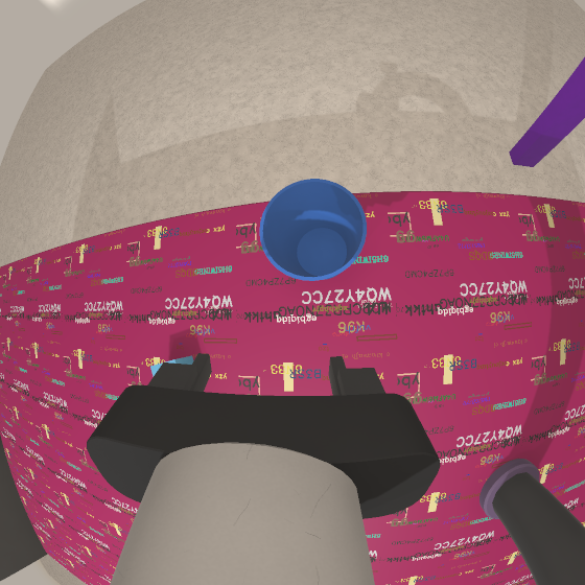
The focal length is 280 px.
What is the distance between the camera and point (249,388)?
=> 12.3 in
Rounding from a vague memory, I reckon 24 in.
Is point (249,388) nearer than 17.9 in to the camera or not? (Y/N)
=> Y
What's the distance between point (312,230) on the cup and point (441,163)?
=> 48.8 in
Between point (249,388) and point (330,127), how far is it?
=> 54.5 in
